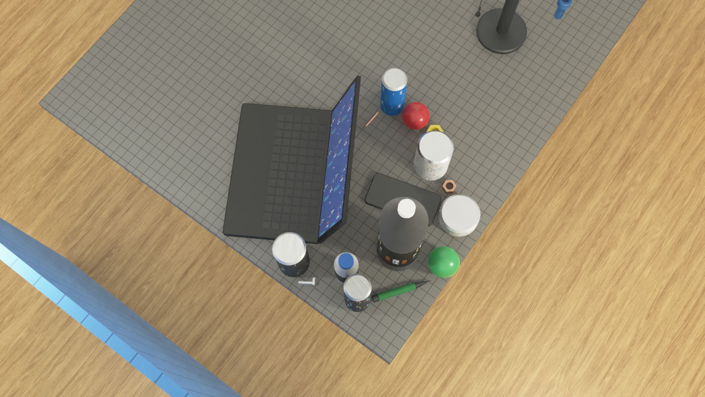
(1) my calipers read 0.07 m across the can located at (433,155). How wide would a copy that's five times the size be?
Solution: 0.35 m
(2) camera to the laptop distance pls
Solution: 1.58 m
